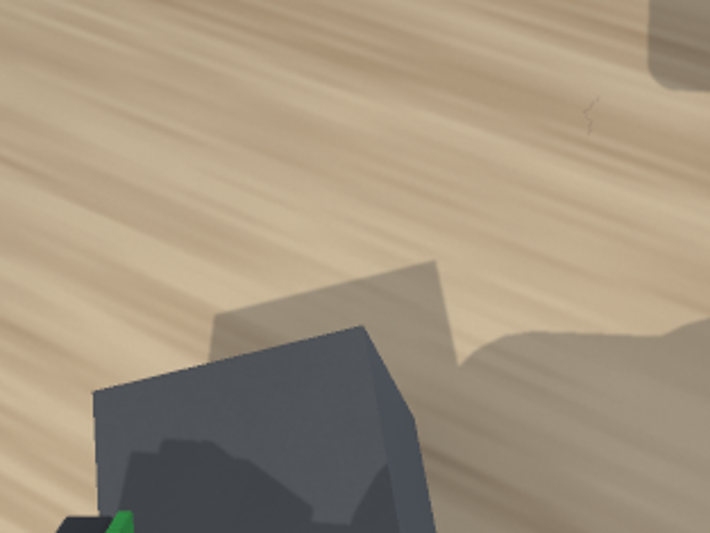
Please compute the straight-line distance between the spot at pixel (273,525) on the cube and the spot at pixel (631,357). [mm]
73
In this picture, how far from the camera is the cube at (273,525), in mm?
144
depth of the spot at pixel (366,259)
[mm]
205
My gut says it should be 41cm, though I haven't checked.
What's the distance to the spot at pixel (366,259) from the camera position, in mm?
205
